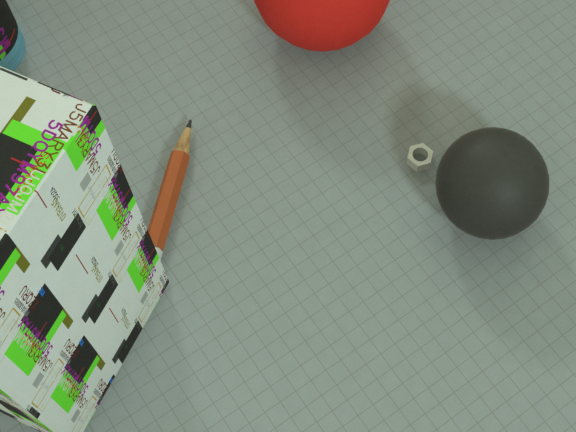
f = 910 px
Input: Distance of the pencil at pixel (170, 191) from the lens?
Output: 477 millimeters
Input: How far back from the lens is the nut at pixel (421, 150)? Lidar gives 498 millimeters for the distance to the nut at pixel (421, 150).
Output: 498 millimeters
